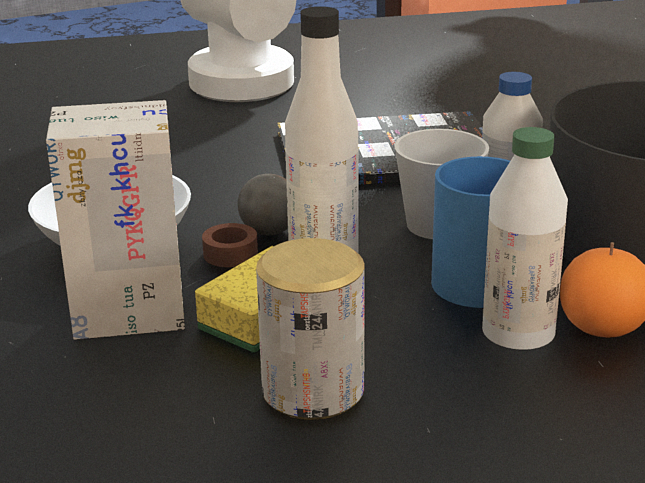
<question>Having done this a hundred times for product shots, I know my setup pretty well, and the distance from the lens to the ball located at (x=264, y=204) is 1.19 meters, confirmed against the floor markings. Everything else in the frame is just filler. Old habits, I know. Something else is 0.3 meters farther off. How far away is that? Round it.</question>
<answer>1.49 meters</answer>
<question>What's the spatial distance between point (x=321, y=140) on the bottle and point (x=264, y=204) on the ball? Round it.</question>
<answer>0.16 meters</answer>
